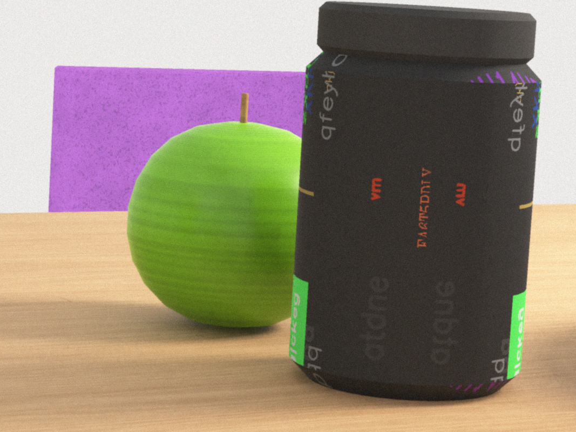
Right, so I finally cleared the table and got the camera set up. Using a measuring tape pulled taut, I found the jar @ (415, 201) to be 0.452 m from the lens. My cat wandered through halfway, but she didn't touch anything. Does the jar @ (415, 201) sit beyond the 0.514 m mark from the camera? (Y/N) N.
